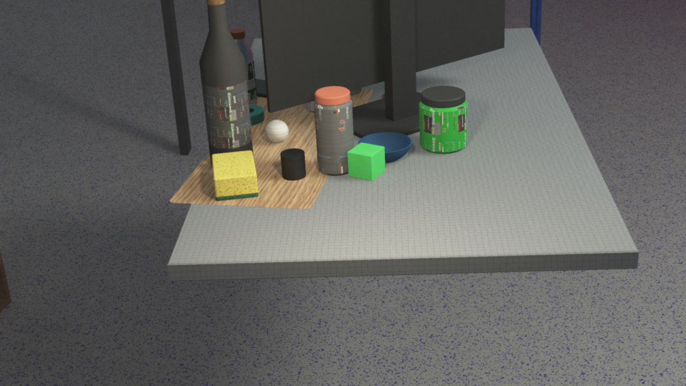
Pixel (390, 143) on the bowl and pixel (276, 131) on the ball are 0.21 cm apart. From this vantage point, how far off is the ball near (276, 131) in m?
1.83m.
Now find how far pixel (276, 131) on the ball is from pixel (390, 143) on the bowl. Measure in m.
Roughly 0.21m. The 0.21 cm figure must have the wrong number or unit.
